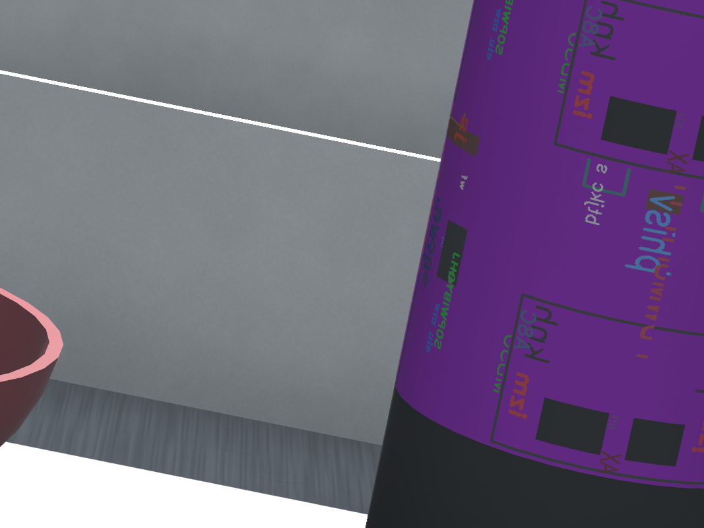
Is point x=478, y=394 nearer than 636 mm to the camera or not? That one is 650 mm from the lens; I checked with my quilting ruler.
no
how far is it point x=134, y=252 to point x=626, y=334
187 mm
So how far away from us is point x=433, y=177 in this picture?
773 mm
